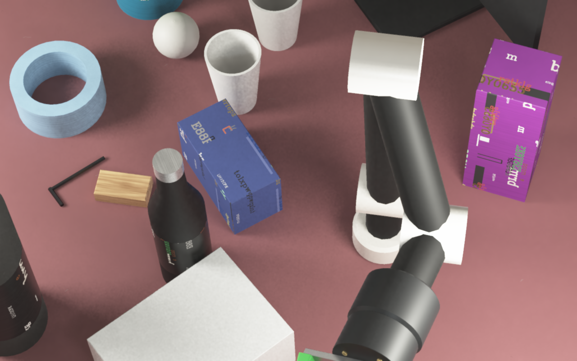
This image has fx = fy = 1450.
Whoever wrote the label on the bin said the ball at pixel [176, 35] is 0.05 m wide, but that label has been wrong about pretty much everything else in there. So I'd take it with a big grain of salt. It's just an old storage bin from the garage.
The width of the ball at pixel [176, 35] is 0.06 m.
